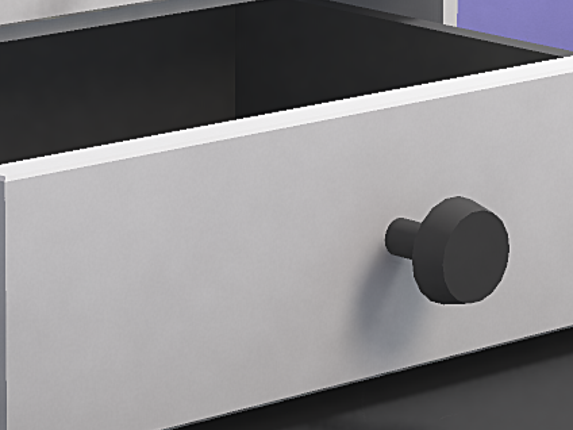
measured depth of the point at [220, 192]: 1019 mm
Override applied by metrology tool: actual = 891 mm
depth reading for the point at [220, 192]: 891 mm
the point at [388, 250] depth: 929 mm
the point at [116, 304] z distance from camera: 876 mm
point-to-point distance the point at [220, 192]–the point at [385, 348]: 67 mm
